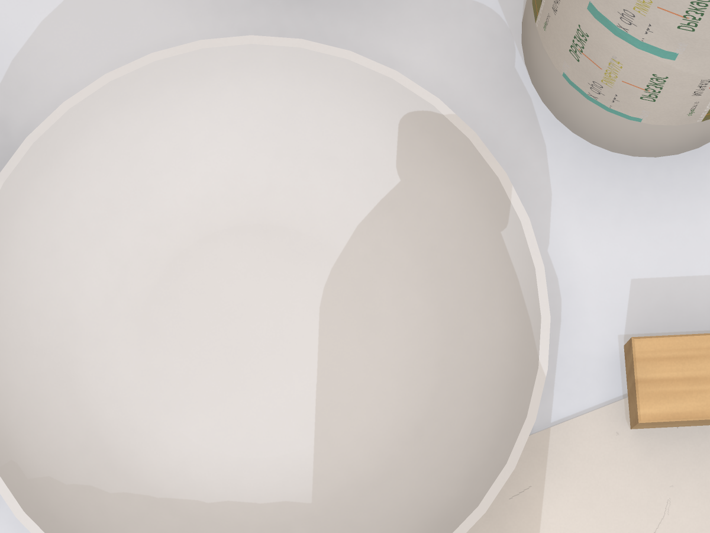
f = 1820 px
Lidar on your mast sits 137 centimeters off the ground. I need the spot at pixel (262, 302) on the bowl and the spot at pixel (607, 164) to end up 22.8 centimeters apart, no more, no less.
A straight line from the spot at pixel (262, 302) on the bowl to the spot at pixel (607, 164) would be 12.9 centimeters long.
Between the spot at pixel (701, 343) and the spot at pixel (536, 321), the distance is 5.9 centimeters.
